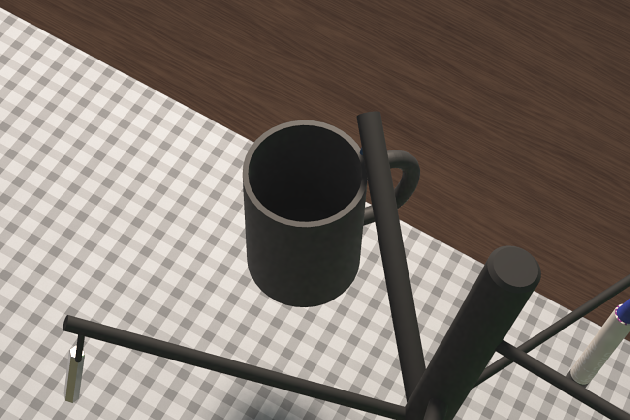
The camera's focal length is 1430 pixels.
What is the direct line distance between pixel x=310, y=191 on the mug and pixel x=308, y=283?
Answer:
6.3cm
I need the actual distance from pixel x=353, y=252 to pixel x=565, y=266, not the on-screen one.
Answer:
133.1cm
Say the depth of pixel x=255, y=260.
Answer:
79.8cm
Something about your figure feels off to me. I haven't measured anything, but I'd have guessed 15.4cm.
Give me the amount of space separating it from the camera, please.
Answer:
79.8cm
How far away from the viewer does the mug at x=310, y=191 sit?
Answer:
82.8cm
